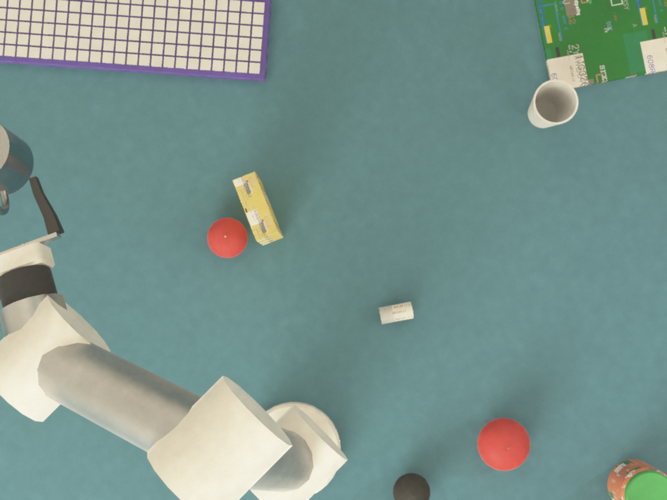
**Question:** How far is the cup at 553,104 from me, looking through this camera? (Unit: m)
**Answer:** 1.8m.

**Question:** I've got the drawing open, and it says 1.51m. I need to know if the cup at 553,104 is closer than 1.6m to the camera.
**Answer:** Yes.

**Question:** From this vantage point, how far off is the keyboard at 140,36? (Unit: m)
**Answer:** 1.51m.

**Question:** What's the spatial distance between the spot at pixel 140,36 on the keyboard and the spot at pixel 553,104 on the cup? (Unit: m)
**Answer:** 0.55m.

